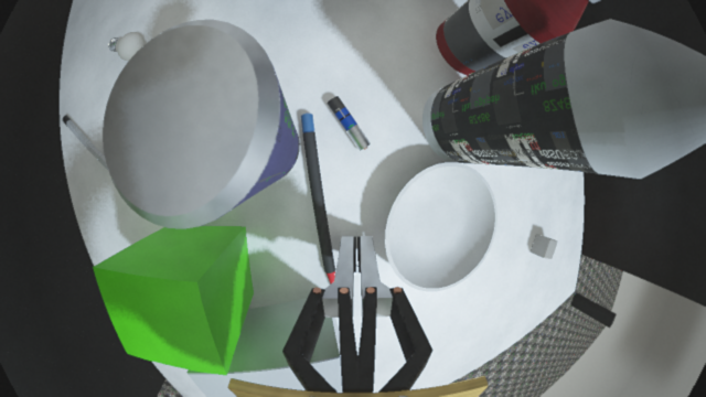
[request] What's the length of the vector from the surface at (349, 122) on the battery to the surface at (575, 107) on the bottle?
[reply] 0.141 meters
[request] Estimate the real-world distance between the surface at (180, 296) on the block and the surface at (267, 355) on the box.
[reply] 0.075 meters
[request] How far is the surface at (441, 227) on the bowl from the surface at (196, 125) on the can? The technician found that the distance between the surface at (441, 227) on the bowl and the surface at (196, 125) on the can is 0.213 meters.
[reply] 0.213 meters
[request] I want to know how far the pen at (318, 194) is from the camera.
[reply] 0.185 meters
